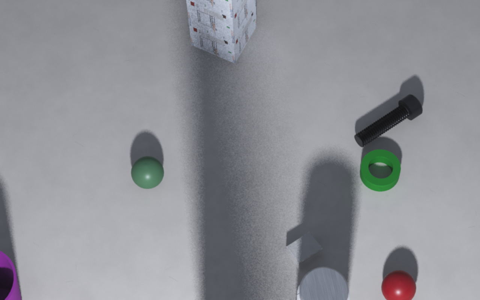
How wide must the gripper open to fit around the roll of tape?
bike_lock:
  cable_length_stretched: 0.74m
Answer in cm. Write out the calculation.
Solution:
Depth ≈ 154.2 cm
Edges: (360, 166), (399, 174)
Apparent size = sqrt((399 - 360)^2 + (174 - 166)^2) = 40 px
Focal length ≈ 1190 px
Physical size = depth * apparent size / focal length = 154.2 * 40 / 1190 = 5.2 cm
